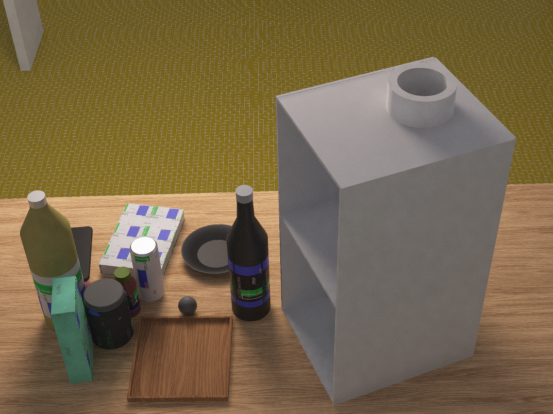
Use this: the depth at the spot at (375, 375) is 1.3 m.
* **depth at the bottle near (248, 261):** 1.3 m
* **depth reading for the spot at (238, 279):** 1.4 m
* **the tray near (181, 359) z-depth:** 1.4 m
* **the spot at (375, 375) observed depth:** 1.3 m
